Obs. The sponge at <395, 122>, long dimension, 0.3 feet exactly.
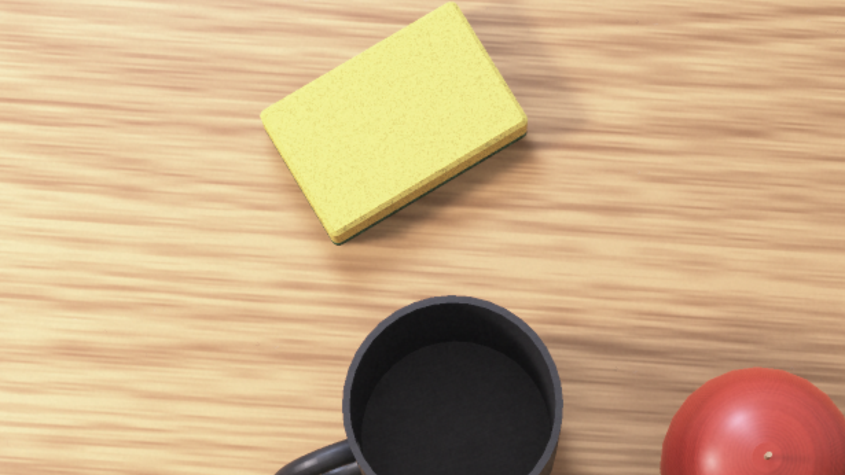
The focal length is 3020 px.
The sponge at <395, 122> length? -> 0.3 feet.
